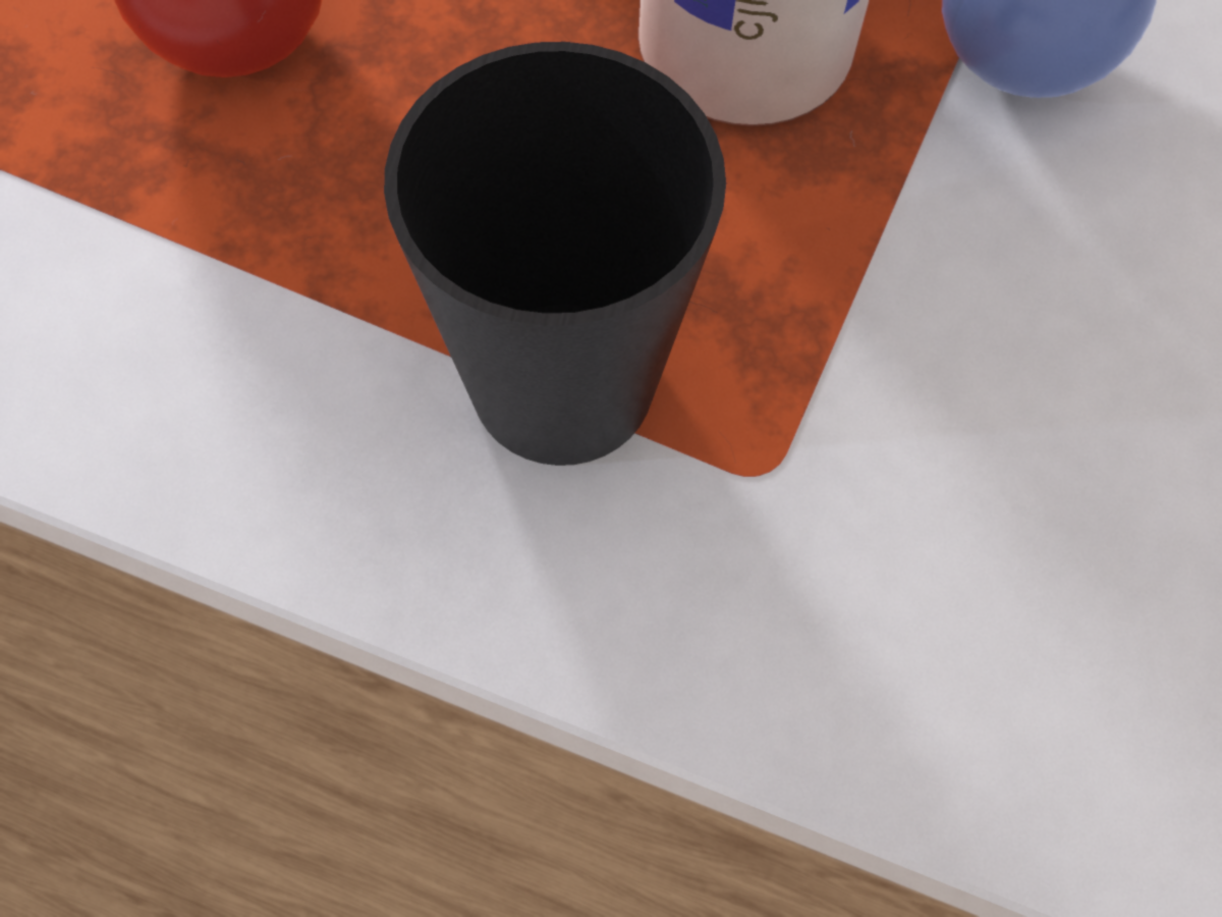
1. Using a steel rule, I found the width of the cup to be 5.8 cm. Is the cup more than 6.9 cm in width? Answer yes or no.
No.
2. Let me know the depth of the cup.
~29.2 cm.
